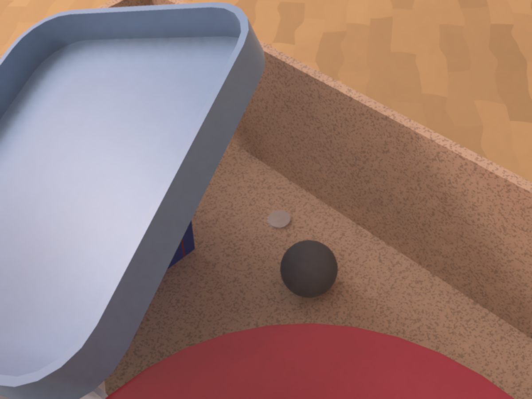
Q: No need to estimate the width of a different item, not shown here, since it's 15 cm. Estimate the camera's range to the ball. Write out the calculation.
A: Real size ≈ 3.9 cm
Edge pixels: (280, 268), (337, 268)
Size in the image = 337 − 280 = 57 px
Focal length ≈ 690 px
Distance = focal length × real size ÷ size in the image = 690 × 3.9 ÷ 57 = 47.2 cm
